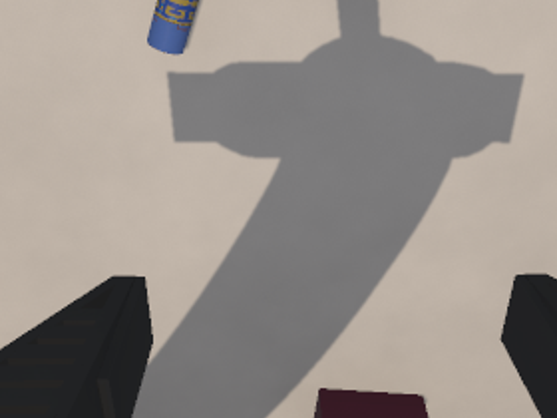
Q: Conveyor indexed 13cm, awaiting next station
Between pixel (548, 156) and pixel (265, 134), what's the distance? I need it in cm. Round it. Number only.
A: 12
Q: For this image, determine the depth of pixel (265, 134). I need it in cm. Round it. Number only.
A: 23
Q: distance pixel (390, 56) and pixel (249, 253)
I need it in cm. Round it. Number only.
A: 11
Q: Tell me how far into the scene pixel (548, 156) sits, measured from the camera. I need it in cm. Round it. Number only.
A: 23
